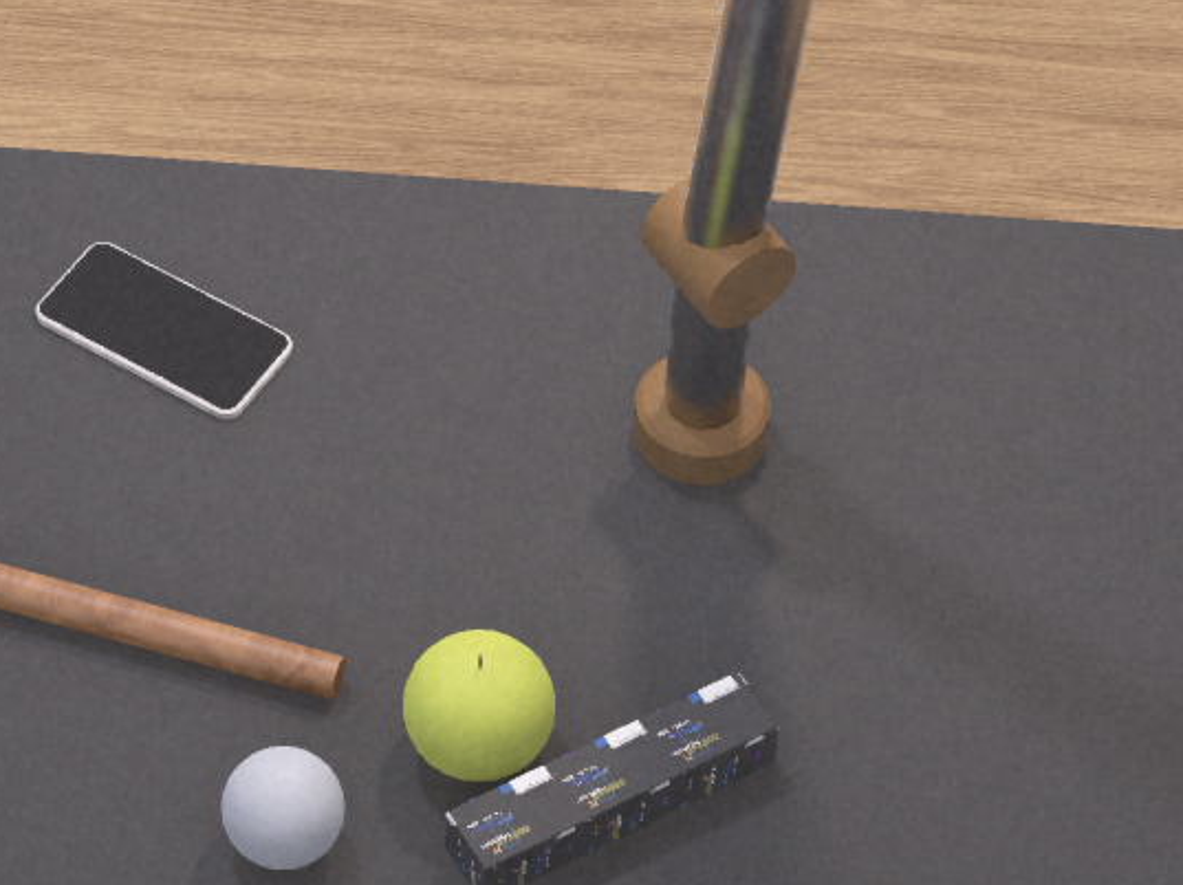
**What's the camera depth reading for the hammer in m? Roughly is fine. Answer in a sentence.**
The distance from the camera to the hammer is 2.3 m.

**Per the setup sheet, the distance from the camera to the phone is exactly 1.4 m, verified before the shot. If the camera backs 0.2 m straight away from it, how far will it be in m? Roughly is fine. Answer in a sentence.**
It works out to 1.6 m.

